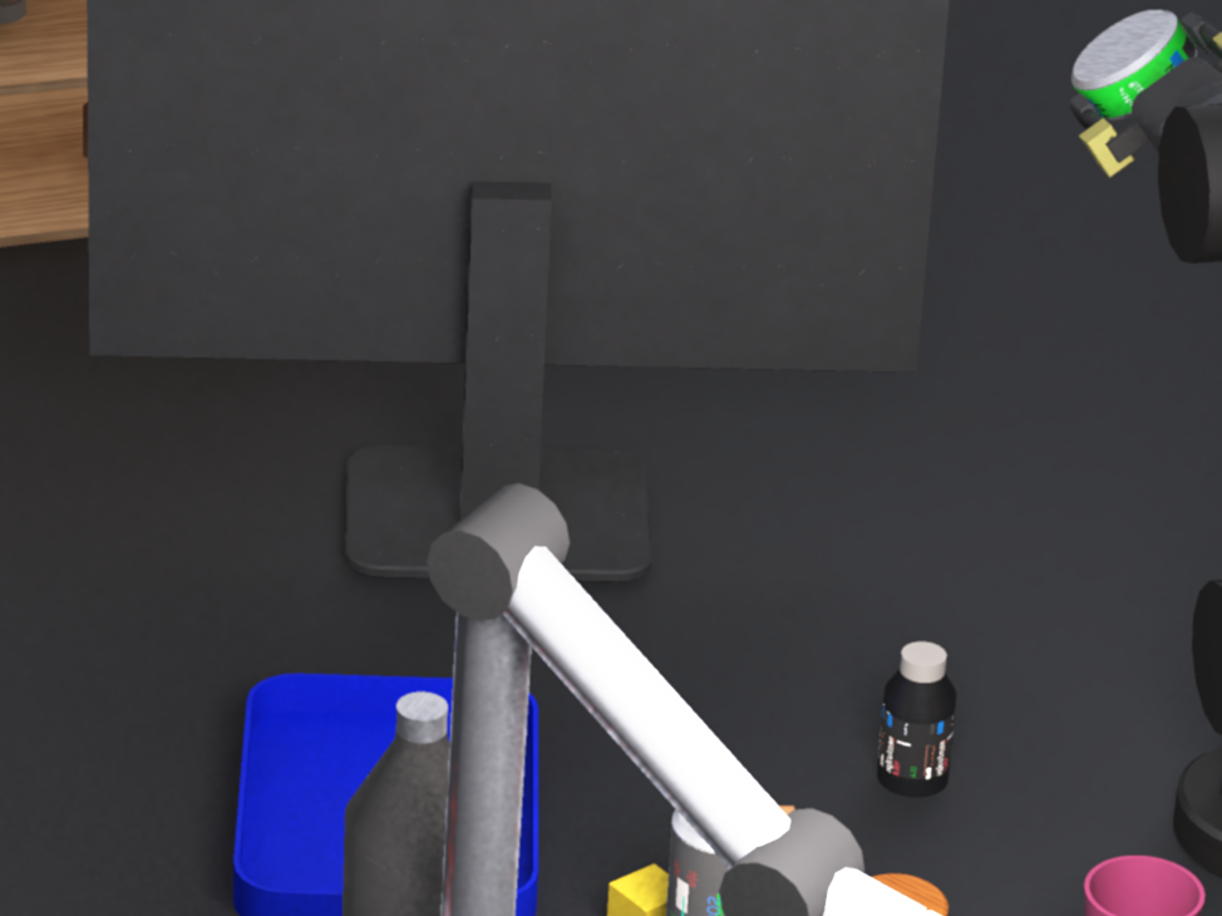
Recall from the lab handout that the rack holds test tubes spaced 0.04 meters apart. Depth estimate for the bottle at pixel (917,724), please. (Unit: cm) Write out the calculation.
Real span ~ 4.8 cm
Edges: (883, 716), (954, 722)
Span in the image = sqrt((954 - 883)**2 + (722 - 716)**2) = 71 px
Focal length ~ 5350 px
Distance from the camera = focal length * real span / span in the image = 5350 * 4.8 / 71 = 361.7 cm
